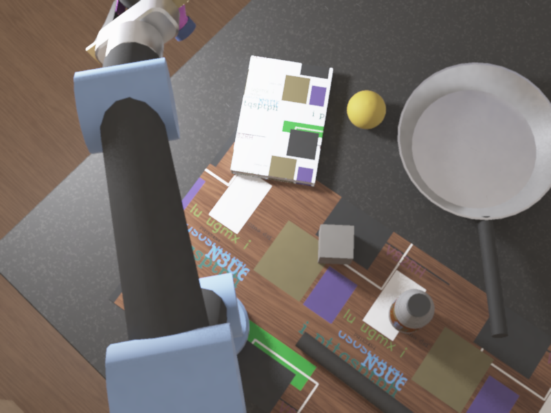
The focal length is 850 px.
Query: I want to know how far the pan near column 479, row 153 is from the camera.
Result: 50.2in
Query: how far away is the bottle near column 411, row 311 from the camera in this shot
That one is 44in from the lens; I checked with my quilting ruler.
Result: 44in
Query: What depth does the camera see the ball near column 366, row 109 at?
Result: 49.1in
